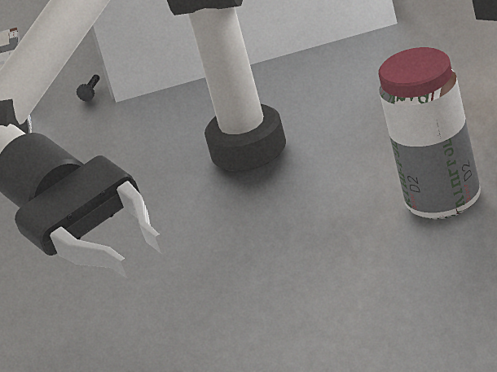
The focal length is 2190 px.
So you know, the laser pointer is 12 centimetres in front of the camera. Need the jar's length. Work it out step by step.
Distance ~ 196.2 cm
Opposite edges: (410, 49), (447, 218)
Apparent size = sqrt((447 - 410)**2 + (218 - 49)**2) = 173 px
Physical size = distance * apparent size / focal length = 196.2 * 173 / 2190 = 15.5 cm
